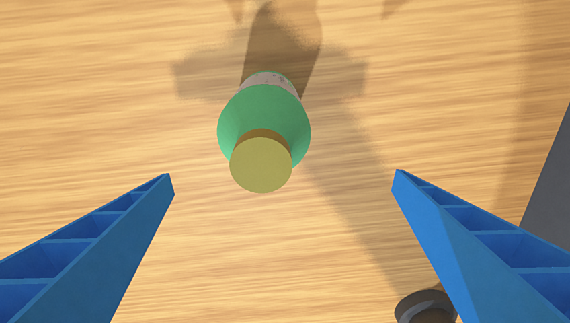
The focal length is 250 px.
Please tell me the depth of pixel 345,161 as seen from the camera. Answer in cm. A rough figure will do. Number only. 28
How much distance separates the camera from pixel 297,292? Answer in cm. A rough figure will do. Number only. 37
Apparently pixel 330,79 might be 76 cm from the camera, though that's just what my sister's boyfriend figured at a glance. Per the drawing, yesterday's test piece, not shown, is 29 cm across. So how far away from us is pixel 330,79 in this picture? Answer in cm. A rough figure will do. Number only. 24
